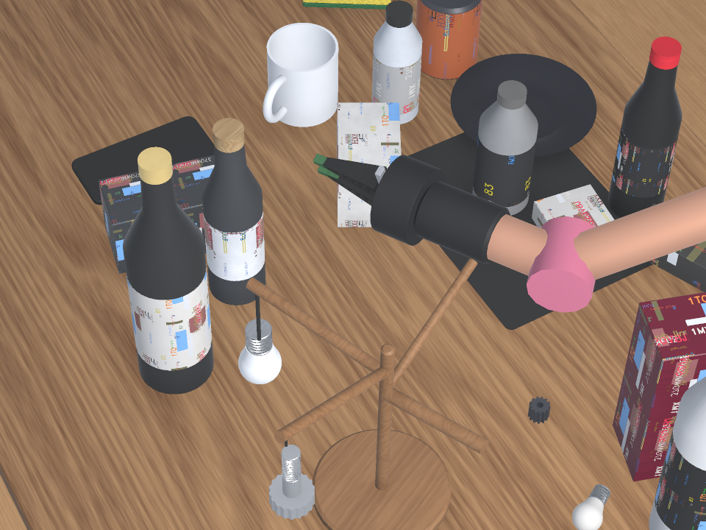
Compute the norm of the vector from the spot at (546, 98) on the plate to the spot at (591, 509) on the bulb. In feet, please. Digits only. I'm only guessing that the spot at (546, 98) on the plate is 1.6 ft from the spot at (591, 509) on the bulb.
1.9
